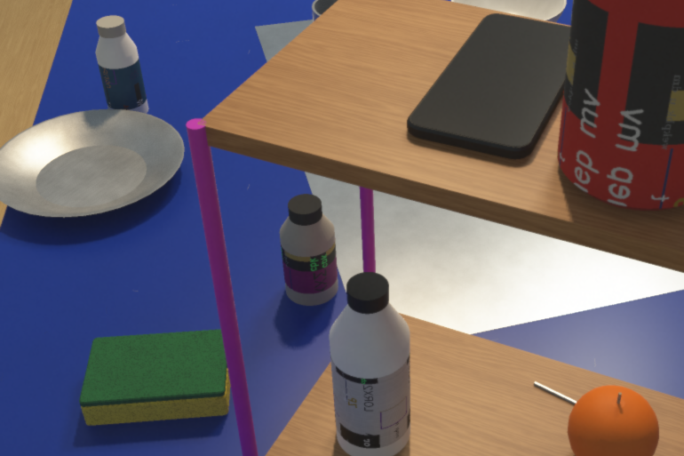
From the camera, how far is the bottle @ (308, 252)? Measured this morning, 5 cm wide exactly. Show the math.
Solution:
Actual size = 5.0 cm (from the question)
Endpoints: (282, 251), (335, 247)
Size in pixels = sqrt((335 - 282)^2 + (251 - 247)^2) = 53 px
Focal length: about 990 px
Depth = focal length * actual size / size in pixels = 990 * 5.0 / 53 = 93.4 cm
